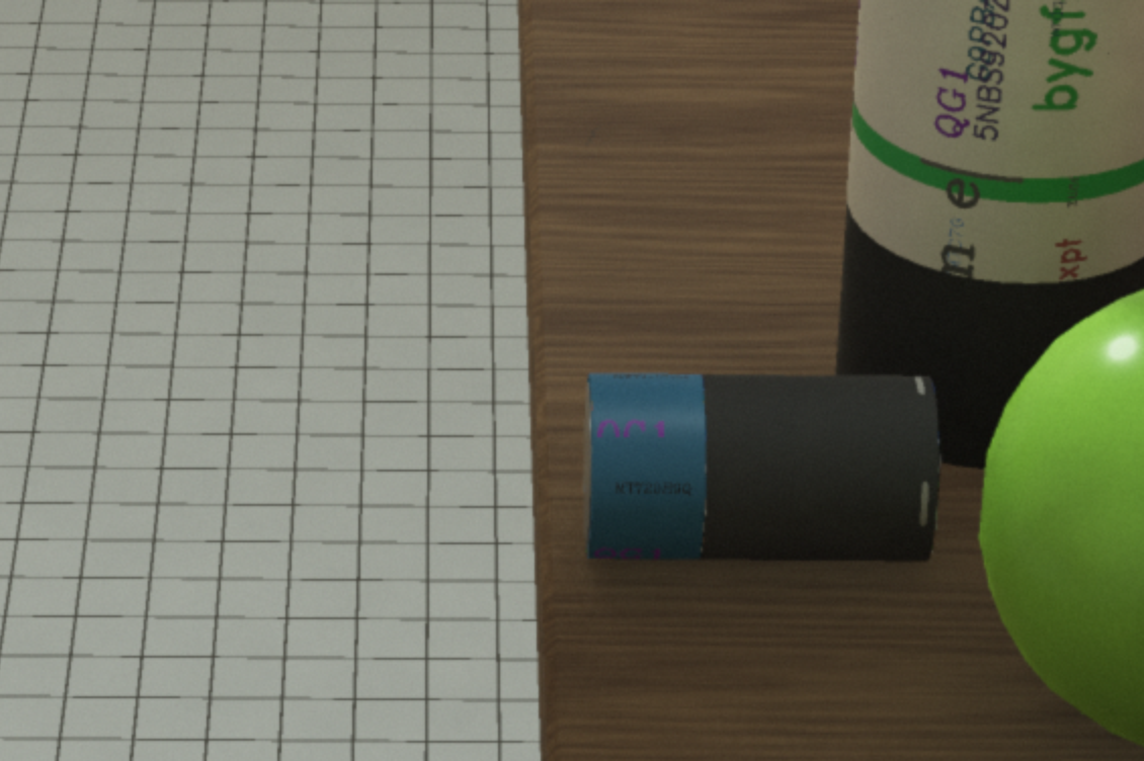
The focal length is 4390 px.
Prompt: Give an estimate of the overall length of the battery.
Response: about 0.062 m

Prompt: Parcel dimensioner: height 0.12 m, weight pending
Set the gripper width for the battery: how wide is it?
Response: about 0.032 m

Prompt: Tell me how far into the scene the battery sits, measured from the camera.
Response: about 0.764 m

